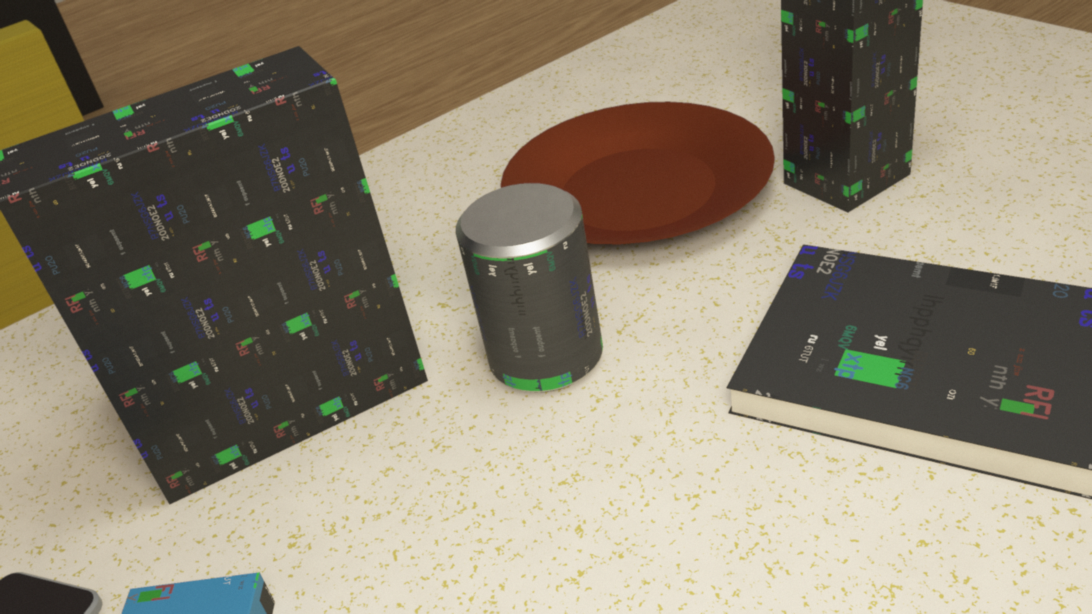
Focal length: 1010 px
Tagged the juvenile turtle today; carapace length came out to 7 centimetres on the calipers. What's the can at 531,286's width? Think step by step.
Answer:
Depth ≈ 58.9 cm
Edge pixels: (472, 303), (591, 273)
Size in pixels = √((591 - 472)² + (303 - 273)²) = 123 px
Physical size = depth · size in pixels / focal length = 58.9 · 123 / 1010 = 7.2 cm
